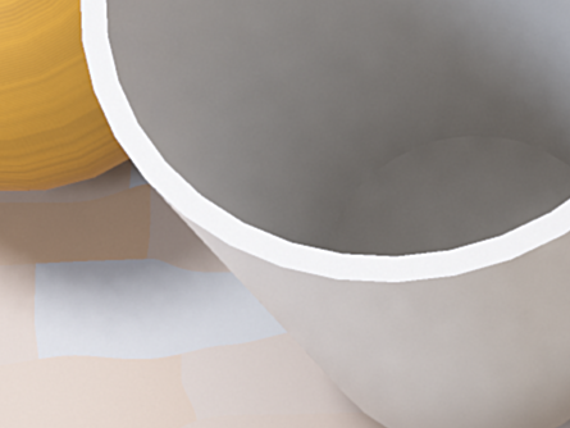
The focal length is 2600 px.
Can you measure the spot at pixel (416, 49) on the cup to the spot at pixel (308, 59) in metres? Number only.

0.02

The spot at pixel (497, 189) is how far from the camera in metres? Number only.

0.41

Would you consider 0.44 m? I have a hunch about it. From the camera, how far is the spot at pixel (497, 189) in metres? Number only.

0.41

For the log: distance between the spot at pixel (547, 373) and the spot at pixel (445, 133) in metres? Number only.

0.07

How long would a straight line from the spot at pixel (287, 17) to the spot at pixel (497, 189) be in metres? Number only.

0.06

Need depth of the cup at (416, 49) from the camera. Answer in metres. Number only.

0.39

